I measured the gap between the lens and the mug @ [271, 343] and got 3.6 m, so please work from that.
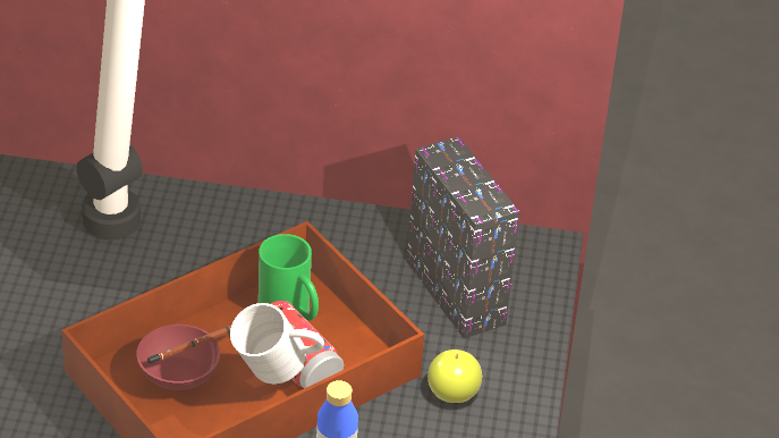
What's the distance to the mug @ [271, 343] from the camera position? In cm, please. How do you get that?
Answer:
Distance from the camera = 360.0 cm (given)
Answer: 360.0 cm
